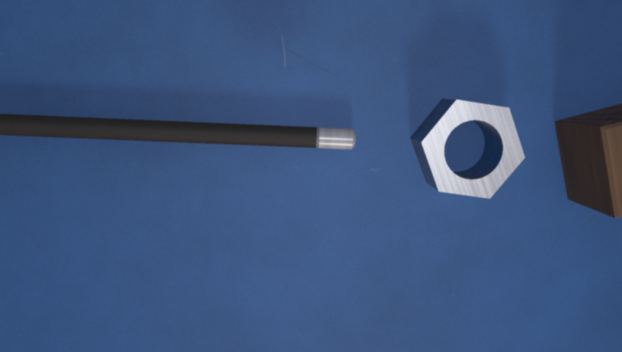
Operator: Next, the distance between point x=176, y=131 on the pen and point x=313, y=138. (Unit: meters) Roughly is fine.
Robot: 0.05 m
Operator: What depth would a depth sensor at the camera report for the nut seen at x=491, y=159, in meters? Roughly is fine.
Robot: 0.19 m
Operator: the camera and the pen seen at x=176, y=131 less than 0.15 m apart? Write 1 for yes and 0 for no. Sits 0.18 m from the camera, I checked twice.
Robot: 0
